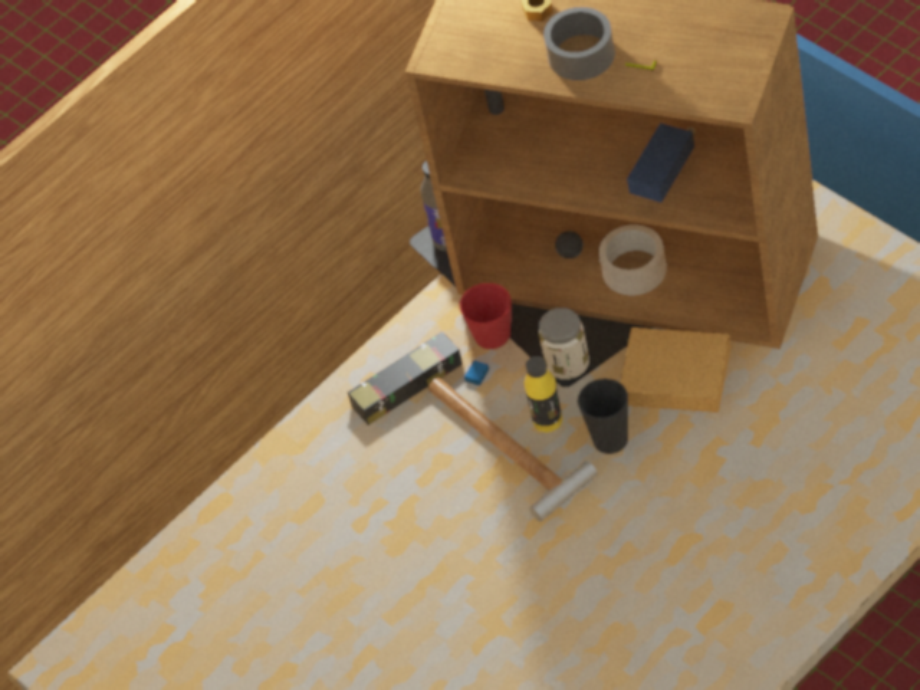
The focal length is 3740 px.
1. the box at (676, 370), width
Probably around 0.15 m.
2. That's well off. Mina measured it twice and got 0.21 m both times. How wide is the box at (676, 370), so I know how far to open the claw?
No need to estimate: it's 0.21 m.
